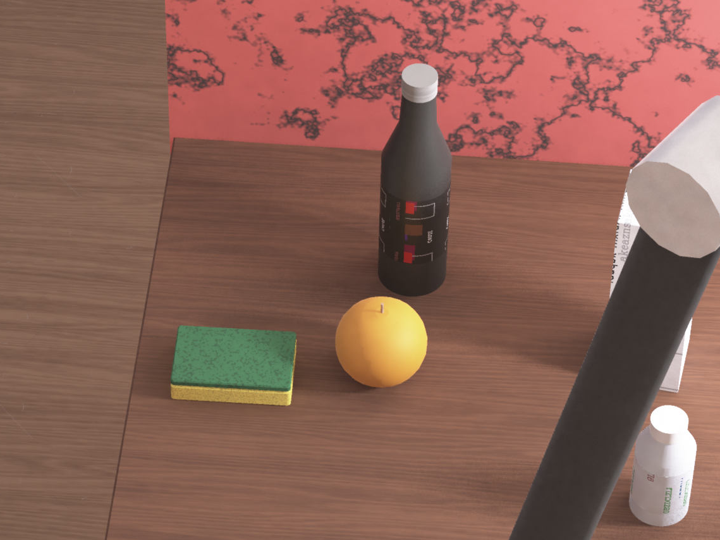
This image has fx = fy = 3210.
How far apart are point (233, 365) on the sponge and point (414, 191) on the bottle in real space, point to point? About 0.21 m.
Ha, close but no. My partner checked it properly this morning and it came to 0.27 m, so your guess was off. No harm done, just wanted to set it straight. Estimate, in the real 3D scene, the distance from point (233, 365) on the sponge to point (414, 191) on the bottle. I get 0.27 m.
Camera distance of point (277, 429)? The depth is 3.42 m.
